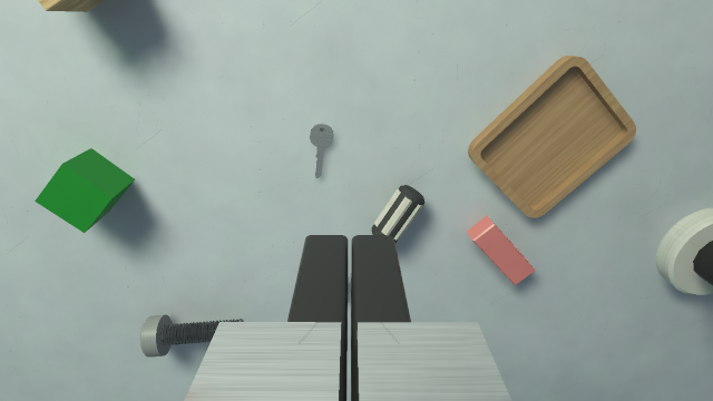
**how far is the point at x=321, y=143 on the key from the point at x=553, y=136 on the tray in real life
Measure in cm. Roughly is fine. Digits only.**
20

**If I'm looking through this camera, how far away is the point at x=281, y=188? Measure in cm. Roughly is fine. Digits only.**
37

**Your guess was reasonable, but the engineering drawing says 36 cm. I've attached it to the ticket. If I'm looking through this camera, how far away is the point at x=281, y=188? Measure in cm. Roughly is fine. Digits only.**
36

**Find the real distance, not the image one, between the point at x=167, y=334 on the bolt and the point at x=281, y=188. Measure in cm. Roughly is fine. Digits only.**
17

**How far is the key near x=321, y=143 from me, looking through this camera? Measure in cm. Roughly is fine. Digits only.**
34

